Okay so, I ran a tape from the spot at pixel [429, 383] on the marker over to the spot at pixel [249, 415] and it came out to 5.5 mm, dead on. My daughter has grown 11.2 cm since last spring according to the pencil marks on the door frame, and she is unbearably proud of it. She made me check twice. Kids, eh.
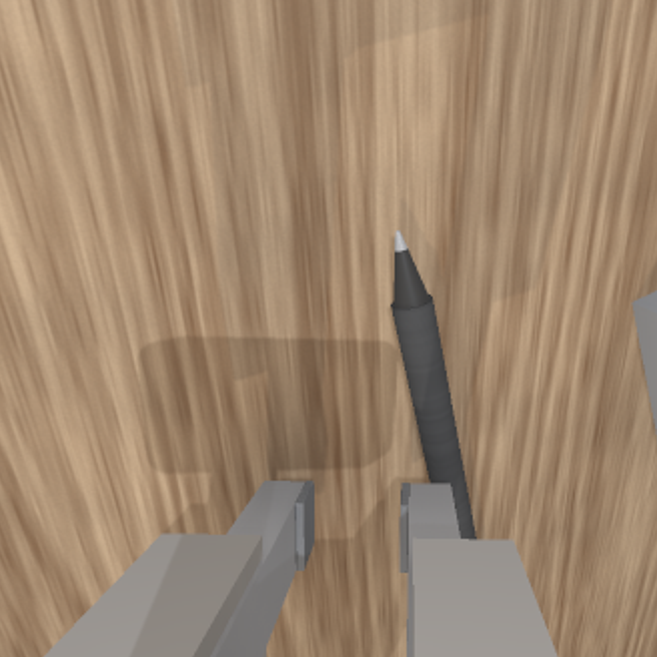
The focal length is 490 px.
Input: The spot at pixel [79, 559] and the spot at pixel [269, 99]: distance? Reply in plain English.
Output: It comes to 14.8 cm.
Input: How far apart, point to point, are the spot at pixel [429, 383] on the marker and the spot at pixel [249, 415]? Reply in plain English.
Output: 5.5 mm can't be right. It looks like about 5.5 cm.
